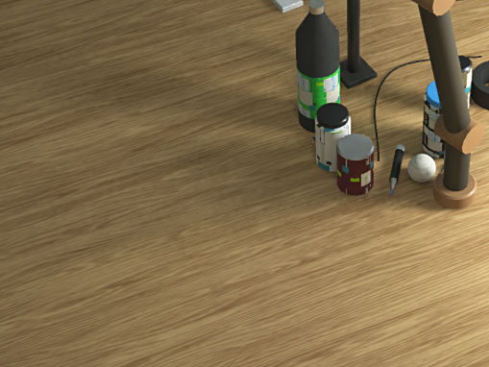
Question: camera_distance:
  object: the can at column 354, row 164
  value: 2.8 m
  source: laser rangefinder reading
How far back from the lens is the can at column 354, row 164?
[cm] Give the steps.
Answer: Distance = 280.0 cm (your figure)
Answer: 280.0 cm
